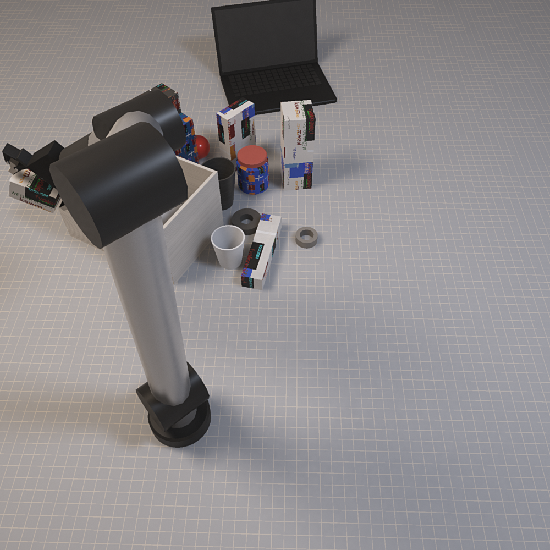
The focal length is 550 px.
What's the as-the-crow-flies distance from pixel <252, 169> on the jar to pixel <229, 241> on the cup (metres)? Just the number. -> 0.2
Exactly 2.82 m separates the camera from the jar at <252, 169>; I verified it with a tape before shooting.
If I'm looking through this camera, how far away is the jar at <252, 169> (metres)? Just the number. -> 2.82
